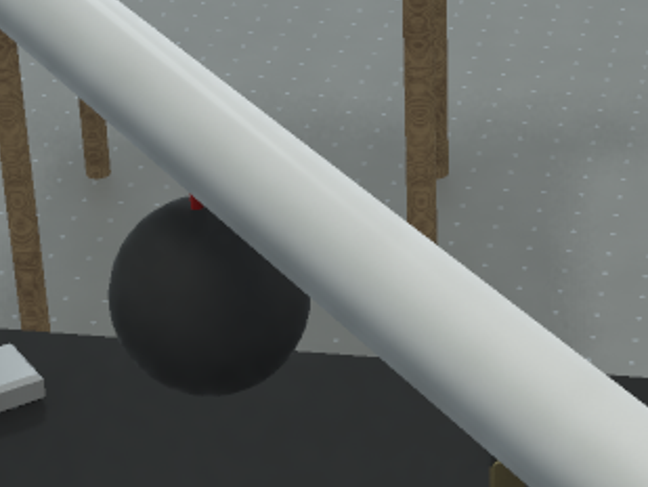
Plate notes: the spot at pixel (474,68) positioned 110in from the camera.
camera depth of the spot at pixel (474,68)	110in
